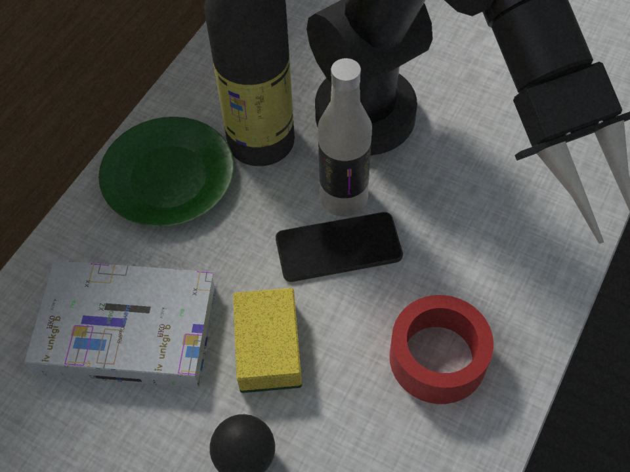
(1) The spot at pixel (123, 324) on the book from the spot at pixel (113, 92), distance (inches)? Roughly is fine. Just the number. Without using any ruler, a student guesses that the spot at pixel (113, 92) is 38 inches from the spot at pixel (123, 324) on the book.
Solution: 27
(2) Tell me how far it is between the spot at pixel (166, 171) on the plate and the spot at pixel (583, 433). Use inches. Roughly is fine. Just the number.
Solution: 45
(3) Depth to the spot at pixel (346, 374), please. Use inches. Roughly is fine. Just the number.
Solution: 37
